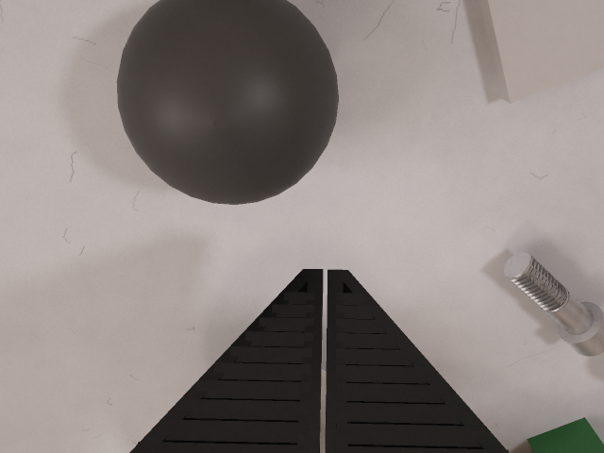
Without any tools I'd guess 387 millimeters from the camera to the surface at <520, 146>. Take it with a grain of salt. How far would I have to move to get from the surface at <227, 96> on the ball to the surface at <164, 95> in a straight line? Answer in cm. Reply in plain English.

The distance from the surface at <227, 96> on the ball to the surface at <164, 95> is 1.4 cm.

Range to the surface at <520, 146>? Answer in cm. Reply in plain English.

The surface at <520, 146> has a depth from the camera of 17.7 cm.

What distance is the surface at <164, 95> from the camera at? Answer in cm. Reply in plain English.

The surface at <164, 95> has a depth from the camera of 11.3 cm.

